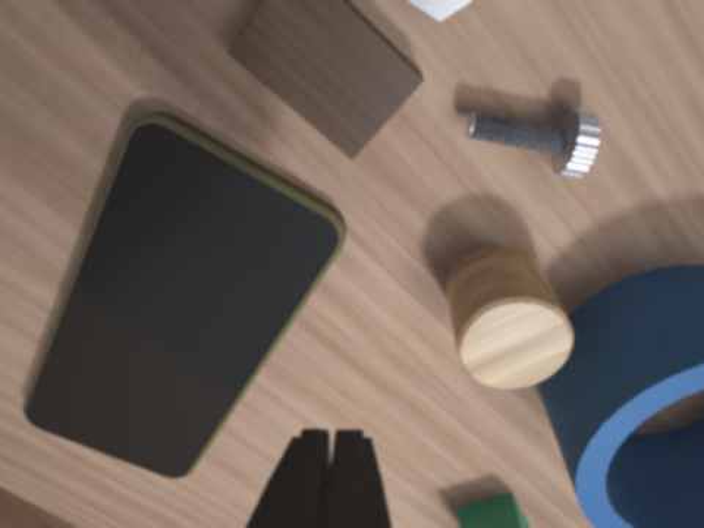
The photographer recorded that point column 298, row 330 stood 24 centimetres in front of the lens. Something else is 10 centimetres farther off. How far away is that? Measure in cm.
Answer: 34 centimetres
